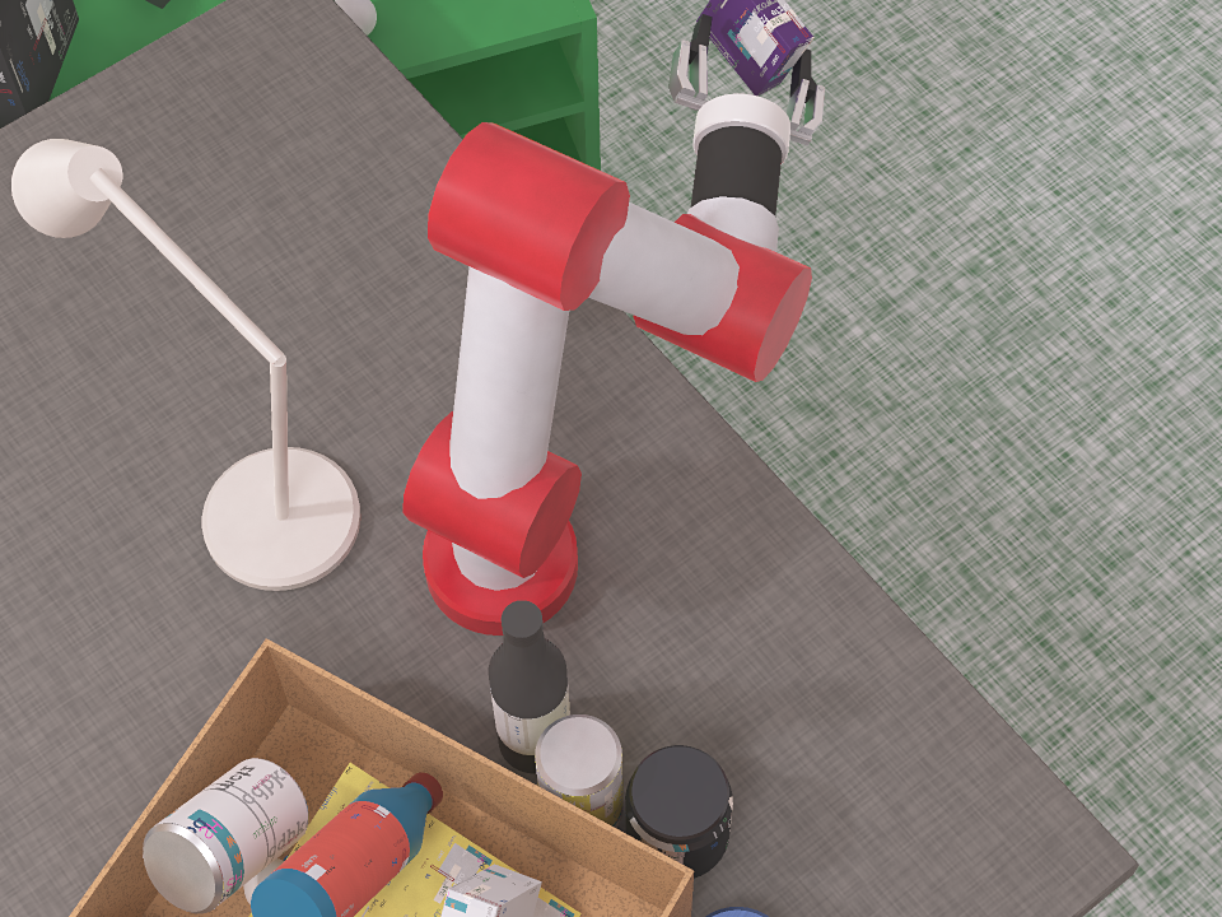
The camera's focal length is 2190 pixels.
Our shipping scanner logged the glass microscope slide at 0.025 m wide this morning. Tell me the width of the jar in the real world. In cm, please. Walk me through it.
Depth: about 167.1 cm
Endpoints: (634, 772), (728, 834)
Size in the image = sqrt((728 - 634)^2 + (834 - 772)^2) = 113 px
Real size = depth * size in the image / focal length = 167.1 * 113 / 2190 = 8.6 cm
